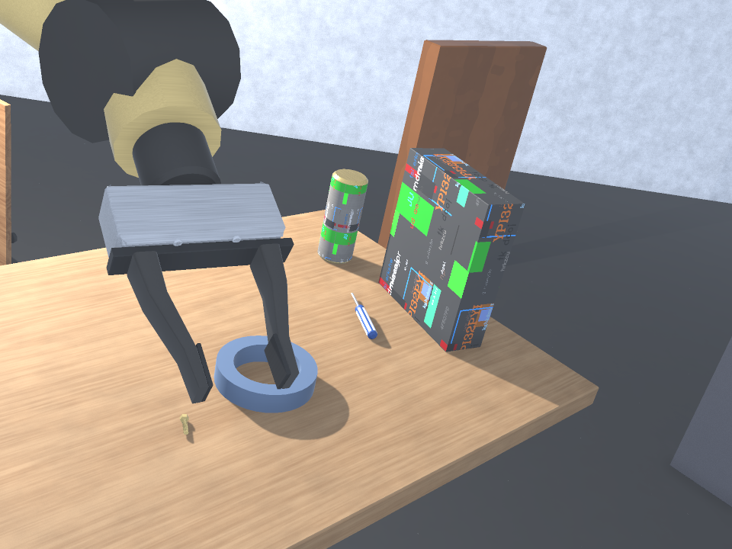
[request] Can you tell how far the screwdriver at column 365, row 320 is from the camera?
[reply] About 104.7 centimetres.
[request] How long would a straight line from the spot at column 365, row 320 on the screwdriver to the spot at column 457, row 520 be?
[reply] About 106 centimetres.
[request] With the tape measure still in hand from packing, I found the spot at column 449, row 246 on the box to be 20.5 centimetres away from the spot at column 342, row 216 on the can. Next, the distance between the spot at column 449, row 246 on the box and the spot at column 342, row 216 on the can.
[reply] 20.5 centimetres.
